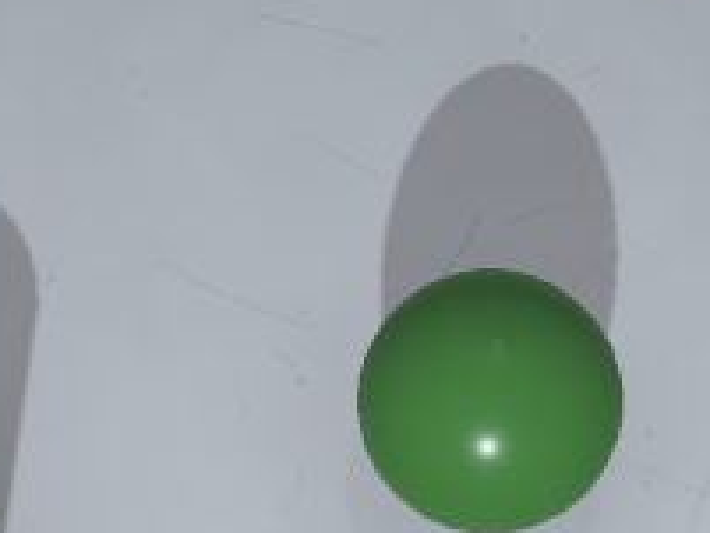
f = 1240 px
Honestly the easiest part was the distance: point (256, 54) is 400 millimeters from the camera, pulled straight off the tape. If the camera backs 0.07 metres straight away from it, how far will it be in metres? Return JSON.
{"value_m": 0.47}
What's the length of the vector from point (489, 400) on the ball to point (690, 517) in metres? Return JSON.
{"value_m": 0.086}
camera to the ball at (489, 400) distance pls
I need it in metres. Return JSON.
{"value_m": 0.272}
